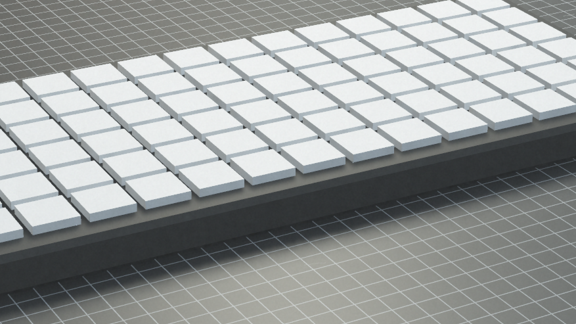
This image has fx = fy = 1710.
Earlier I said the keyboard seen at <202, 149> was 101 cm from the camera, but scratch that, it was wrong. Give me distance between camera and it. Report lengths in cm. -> 57.5 centimetres
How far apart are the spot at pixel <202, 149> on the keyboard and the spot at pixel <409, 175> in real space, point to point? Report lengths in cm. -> 7 centimetres
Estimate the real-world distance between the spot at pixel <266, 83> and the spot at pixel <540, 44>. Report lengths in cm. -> 11.3 centimetres
